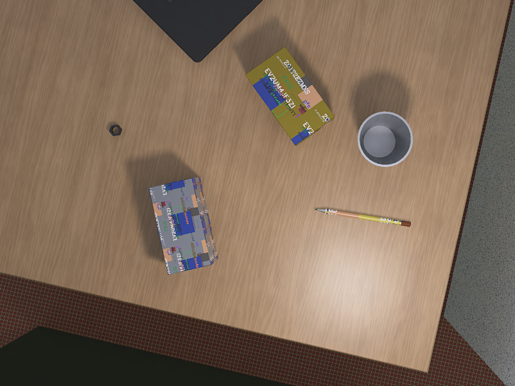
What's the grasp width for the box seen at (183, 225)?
roughly 7.9 centimetres

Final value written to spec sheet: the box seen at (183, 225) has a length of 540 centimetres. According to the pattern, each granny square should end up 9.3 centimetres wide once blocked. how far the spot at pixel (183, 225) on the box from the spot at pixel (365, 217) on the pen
roughly 27.1 centimetres

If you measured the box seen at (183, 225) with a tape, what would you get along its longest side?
That 540 centimetres doesn't fit this picture. I'd estimate 12.6 centimetres.

